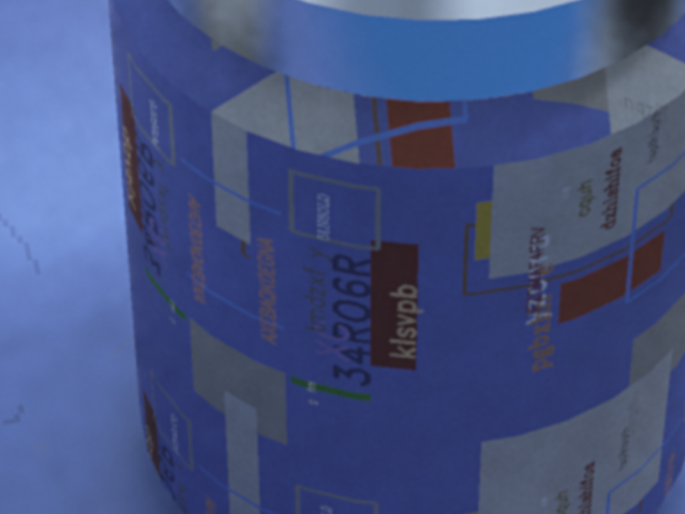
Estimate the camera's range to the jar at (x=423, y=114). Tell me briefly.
The z-distance from the camera to the jar at (x=423, y=114) is 0.31 m.

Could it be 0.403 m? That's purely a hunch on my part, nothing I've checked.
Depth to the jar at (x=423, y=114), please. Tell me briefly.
Measured from the camera, the jar at (x=423, y=114) is 0.31 m away.

